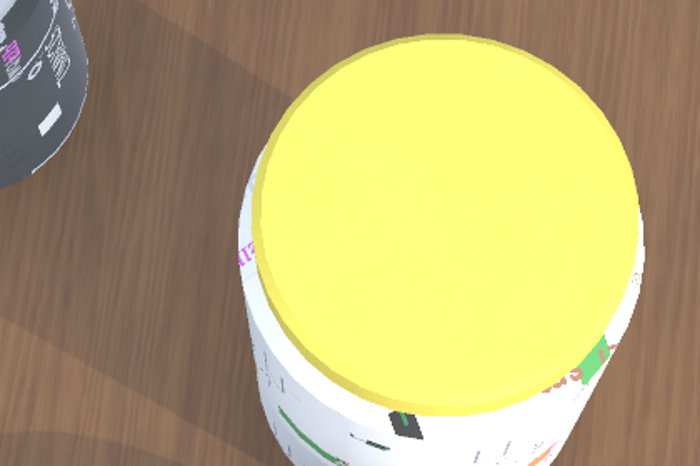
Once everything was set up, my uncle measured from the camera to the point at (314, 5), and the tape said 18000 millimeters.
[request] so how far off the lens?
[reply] I think there's been a mix-up: it looks like 585 millimeters, not 18000 millimeters.
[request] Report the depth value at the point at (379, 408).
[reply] That's 433 millimeters.
